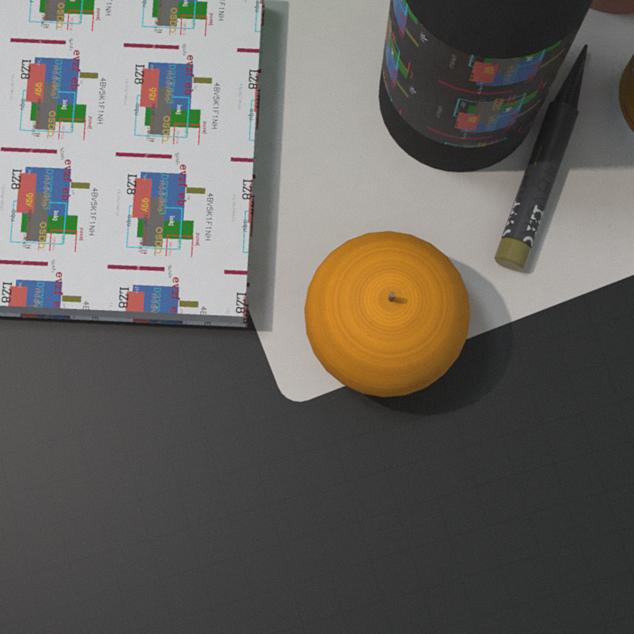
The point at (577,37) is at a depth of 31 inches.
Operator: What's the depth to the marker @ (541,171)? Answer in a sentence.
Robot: The camera sees the marker @ (541,171) at a depth of 29.8 inches.
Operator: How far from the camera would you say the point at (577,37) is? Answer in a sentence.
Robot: The z-distance from the camera to the point at (577,37) is 31 inches.
